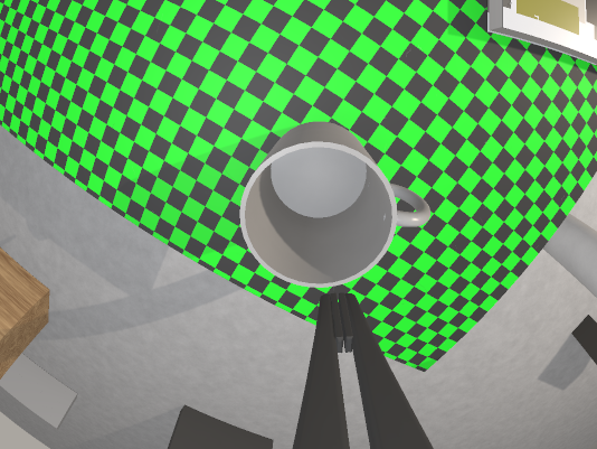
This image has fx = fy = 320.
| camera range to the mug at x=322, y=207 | 29.5 centimetres |
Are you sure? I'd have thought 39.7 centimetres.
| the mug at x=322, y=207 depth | 29.5 centimetres |
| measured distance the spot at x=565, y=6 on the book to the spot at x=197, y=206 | 40.6 centimetres |
